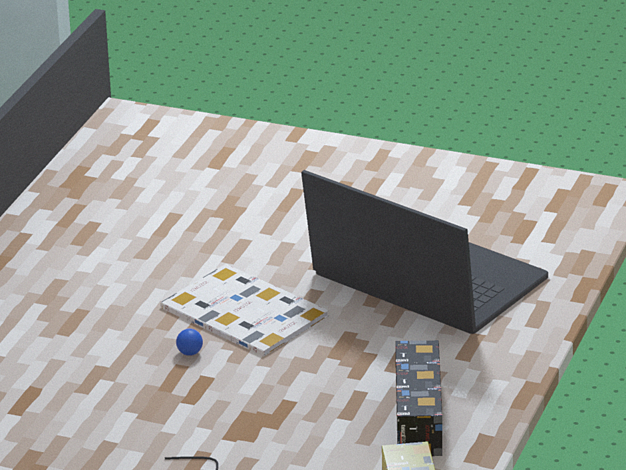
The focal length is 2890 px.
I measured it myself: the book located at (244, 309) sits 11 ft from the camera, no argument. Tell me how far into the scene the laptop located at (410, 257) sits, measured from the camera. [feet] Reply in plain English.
The range from the camera to the laptop located at (410, 257) is 10.8 ft.
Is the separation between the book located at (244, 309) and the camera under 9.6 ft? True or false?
false
